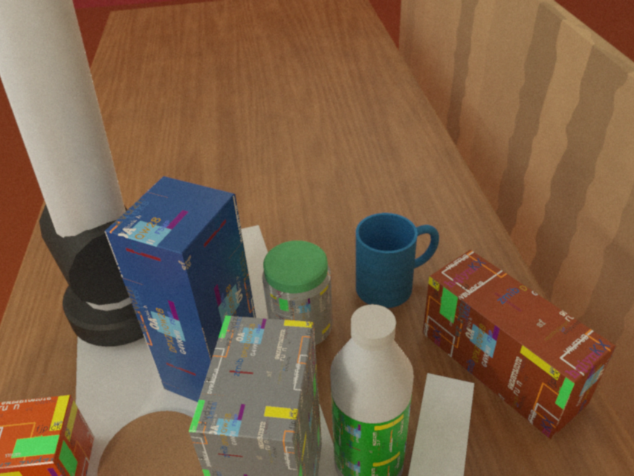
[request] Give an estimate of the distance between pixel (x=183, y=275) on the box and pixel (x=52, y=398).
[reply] 179 mm.
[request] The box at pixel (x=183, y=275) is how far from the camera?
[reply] 437 mm.
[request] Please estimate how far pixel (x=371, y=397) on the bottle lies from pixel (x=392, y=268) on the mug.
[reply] 224 mm.
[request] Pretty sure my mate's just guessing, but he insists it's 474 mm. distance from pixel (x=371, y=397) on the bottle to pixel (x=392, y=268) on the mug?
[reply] 224 mm.
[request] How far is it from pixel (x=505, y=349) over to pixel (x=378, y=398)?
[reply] 171 mm.
